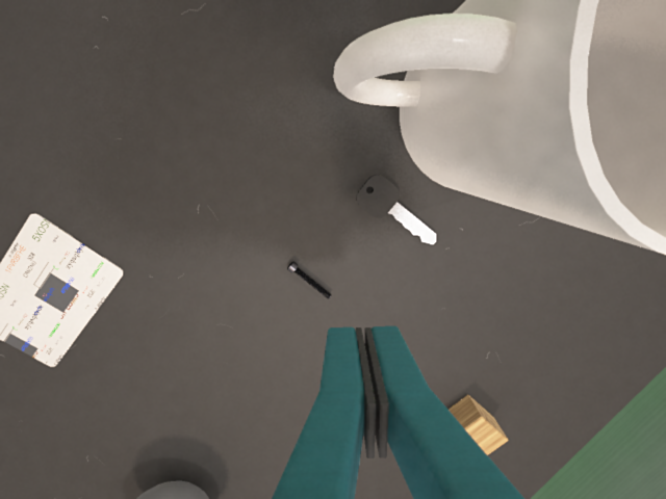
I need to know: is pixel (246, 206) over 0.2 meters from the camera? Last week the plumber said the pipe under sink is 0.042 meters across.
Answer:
no
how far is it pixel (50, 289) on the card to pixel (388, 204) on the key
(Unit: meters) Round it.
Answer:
0.2
